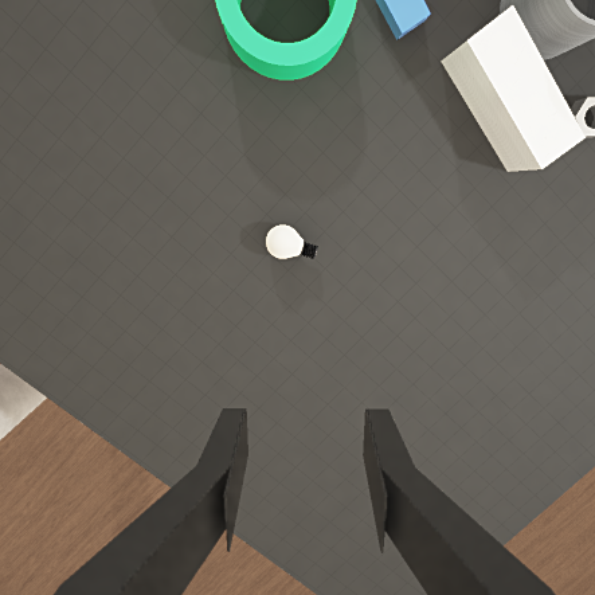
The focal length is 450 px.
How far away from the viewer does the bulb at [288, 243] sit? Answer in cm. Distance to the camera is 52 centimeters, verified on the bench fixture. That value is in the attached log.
52 centimeters

